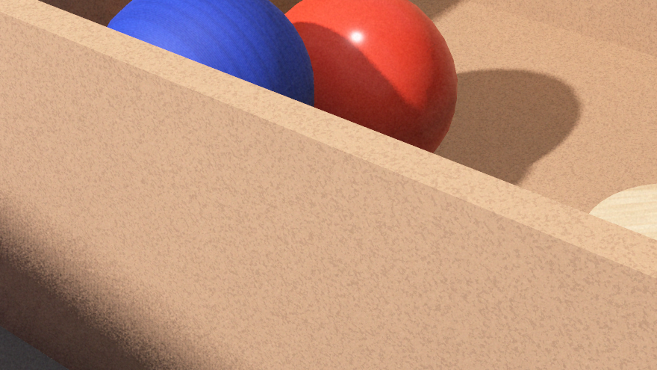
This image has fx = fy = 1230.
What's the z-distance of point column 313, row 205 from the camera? The depth of point column 313, row 205 is 24.4 cm.
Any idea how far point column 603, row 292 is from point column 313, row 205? From point column 603, row 292 to point column 313, row 205 it is 6.4 cm.
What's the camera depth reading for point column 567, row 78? The z-distance from the camera to point column 567, row 78 is 47 cm.
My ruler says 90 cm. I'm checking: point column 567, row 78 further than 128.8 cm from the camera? No
